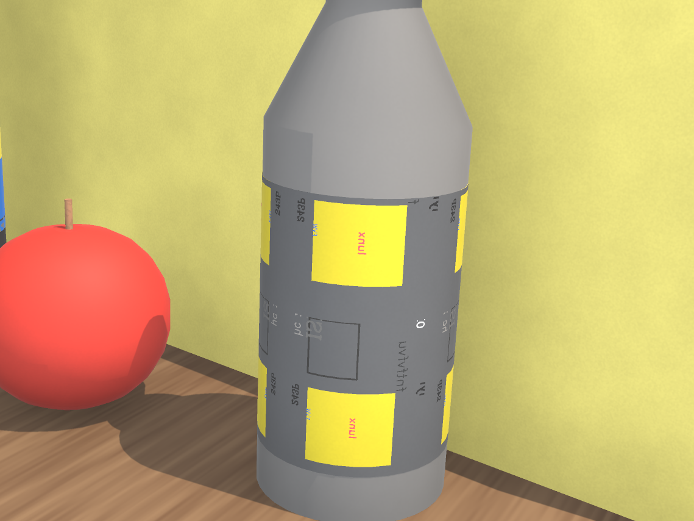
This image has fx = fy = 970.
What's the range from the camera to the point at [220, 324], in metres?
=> The depth is 0.376 m.
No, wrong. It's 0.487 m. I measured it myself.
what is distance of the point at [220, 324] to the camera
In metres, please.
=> You said it's 0.487 m.
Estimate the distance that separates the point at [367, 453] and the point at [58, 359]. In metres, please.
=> Straight line: 0.137 m.
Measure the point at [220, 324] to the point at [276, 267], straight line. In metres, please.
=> Straight line: 0.152 m.
